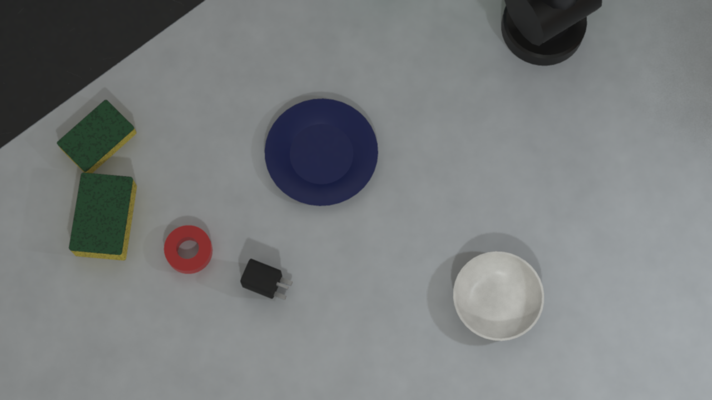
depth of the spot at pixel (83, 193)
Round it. Looks like 6 feet.
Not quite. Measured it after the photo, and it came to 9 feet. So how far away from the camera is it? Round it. It's 9 feet away.
